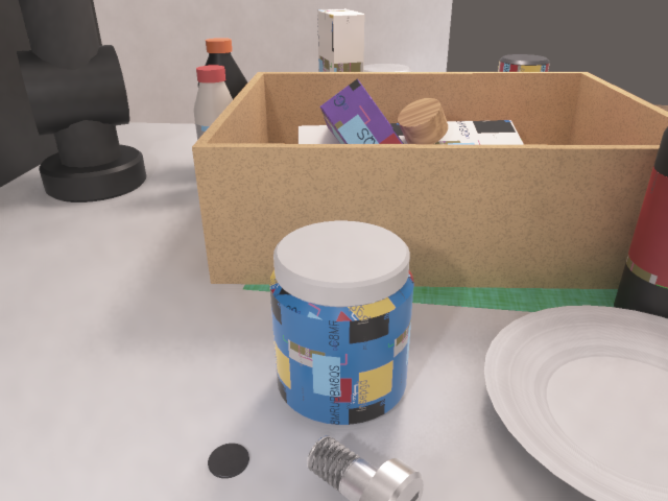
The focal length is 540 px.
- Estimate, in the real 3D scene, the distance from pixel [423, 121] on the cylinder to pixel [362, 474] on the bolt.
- 35 centimeters
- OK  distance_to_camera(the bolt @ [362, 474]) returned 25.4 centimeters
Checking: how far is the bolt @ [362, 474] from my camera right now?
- 25.4 centimeters
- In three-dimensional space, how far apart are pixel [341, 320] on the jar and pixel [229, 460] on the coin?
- 10.2 centimeters
